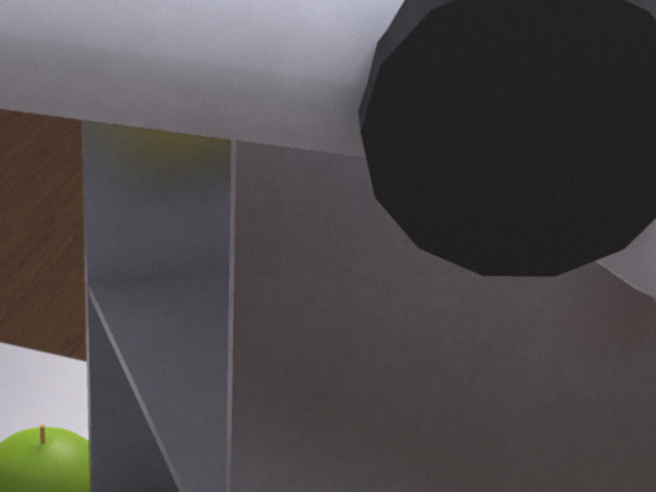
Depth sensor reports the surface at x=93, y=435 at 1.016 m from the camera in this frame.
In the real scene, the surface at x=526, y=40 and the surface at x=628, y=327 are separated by 0.278 m, point to point.
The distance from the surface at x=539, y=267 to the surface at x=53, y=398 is 0.752 m.
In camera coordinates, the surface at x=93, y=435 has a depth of 1.016 m.
